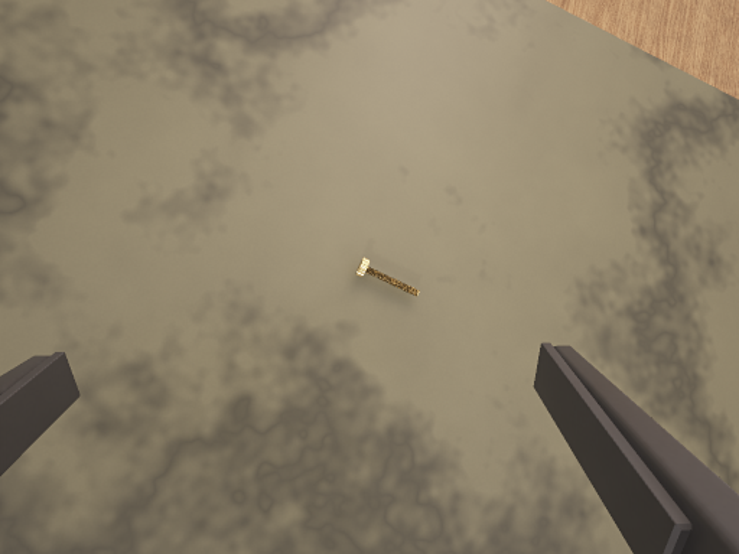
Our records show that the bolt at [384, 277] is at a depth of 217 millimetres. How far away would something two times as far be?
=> 434 millimetres
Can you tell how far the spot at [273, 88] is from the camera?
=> approx. 229 millimetres
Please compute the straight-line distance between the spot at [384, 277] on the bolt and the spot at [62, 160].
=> approx. 170 millimetres
